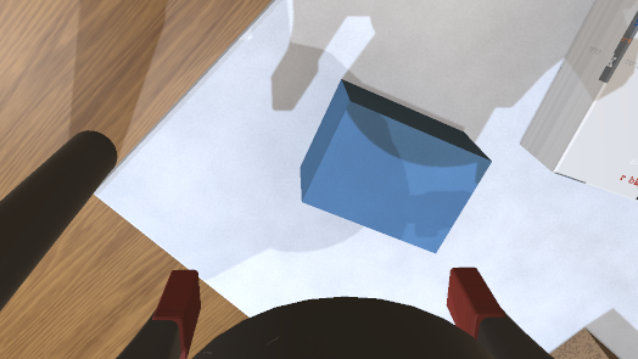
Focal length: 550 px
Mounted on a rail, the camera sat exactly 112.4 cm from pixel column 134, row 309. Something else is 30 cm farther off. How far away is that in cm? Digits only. 142.4
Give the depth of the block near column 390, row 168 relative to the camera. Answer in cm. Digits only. 21.5
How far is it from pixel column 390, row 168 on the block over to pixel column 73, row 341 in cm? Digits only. 113.9
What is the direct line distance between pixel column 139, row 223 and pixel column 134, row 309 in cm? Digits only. 94.7
